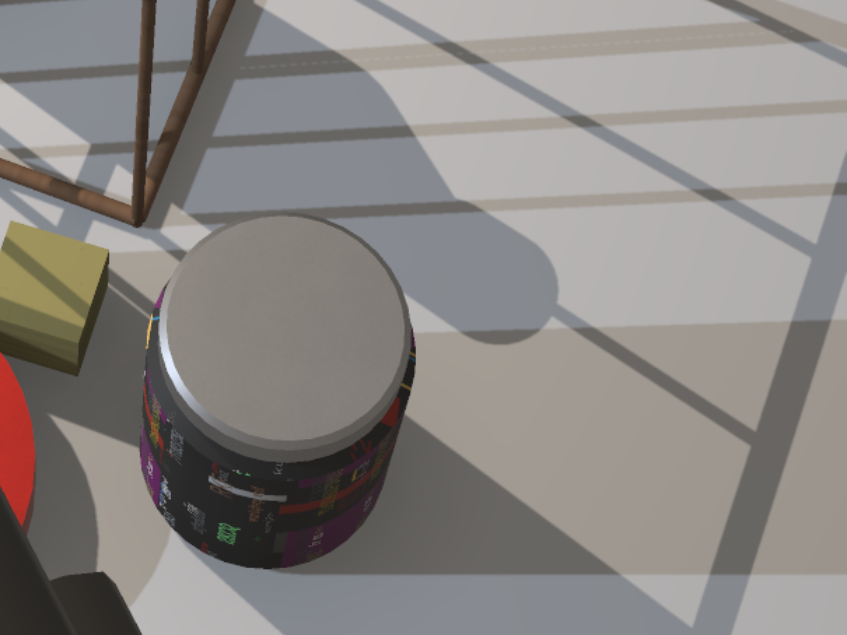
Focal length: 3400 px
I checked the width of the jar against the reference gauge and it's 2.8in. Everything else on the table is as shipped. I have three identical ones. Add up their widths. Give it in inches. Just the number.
8.4

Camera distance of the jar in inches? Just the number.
35.6

